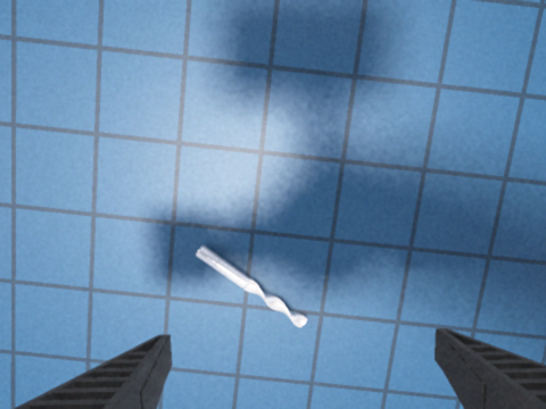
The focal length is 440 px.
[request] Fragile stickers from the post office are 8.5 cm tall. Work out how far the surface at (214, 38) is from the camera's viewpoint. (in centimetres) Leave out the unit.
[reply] 20.1
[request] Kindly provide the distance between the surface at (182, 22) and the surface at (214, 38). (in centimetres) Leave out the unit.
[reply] 1.6
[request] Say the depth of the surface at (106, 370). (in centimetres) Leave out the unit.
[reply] 11.7
